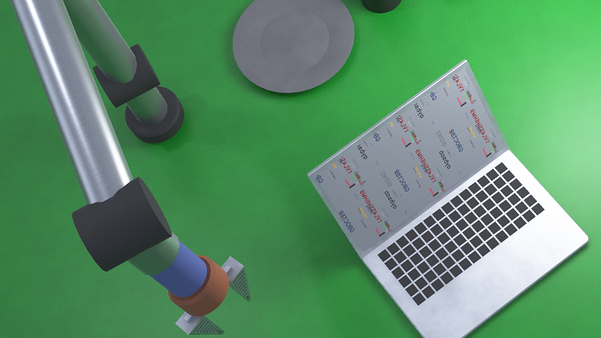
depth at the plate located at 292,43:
6.2 feet
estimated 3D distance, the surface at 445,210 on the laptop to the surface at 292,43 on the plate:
1.4 feet
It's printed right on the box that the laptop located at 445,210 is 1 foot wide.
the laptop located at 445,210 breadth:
1 foot
